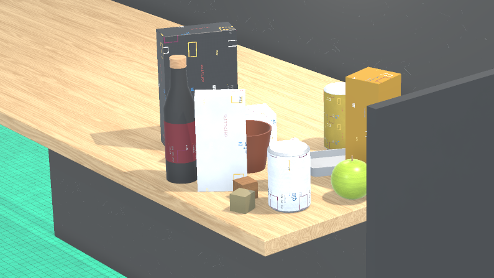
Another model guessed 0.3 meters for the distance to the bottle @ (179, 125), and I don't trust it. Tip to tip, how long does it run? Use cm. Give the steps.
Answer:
Distance from the camera ≈ 283.1 cm
Opposite edges: (176, 54), (181, 183)
Apparent size = √((181 - 176)² + (183 - 54)²) = 129 px
Focal length ≈ 1580 px
Real size = distance from the camera · apparent size / focal length = 283.1 · 129 / 1580 = 23.1 cm
